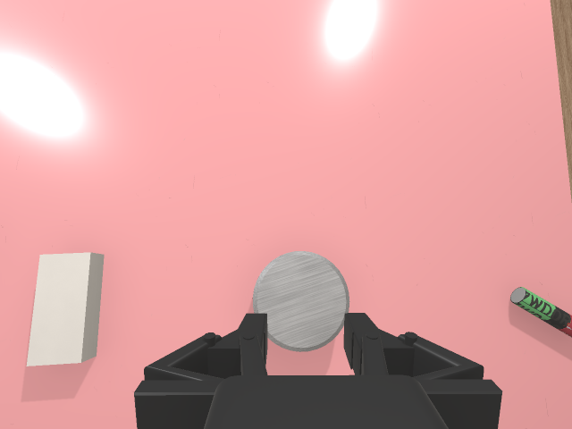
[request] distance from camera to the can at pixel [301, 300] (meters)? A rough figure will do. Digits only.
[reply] 0.26
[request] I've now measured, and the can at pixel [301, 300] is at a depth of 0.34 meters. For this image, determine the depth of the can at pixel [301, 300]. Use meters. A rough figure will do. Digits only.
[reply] 0.34
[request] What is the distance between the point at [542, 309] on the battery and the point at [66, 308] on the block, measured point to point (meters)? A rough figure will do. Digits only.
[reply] 0.57
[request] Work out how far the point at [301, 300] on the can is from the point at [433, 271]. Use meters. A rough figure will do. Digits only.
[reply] 0.19
